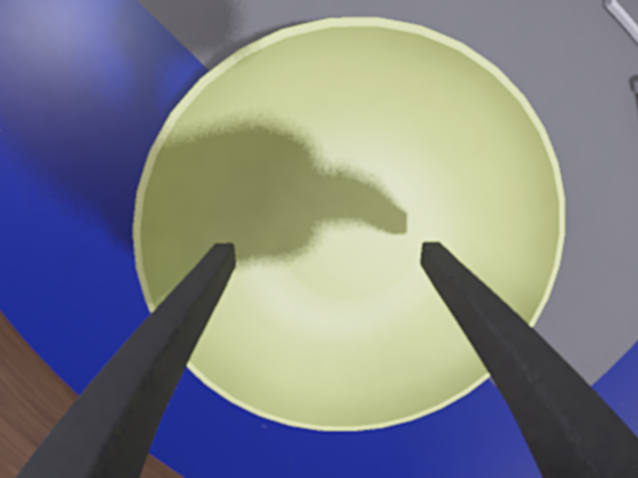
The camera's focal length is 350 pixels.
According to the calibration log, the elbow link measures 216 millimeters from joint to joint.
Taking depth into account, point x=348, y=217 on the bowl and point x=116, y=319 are 156 millimeters apart.
